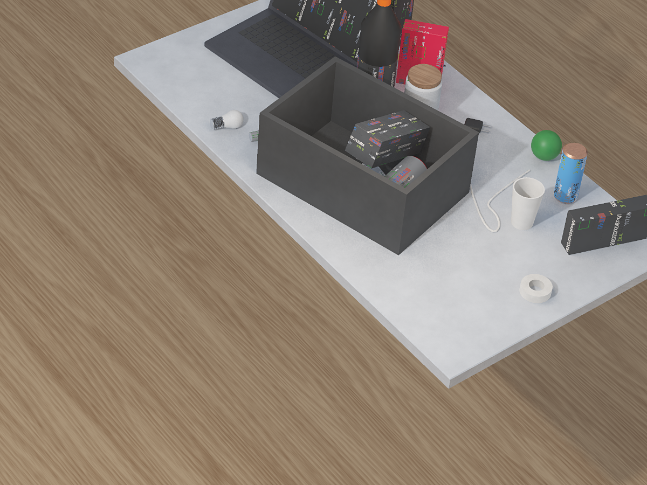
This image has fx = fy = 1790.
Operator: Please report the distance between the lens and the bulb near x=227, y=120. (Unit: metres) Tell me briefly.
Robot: The camera is 3.94 metres from the bulb near x=227, y=120.
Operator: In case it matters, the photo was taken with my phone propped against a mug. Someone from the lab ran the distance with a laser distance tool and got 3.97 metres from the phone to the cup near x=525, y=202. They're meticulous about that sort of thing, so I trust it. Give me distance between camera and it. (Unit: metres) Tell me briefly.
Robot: That's given as 3.97 metres.
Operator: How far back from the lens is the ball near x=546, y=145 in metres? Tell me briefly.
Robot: That's 4.17 metres.
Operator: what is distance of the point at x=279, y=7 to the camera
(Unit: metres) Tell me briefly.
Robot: Depth: 4.54 metres.
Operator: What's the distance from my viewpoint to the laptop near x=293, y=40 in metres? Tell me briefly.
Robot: It's 4.47 metres away.
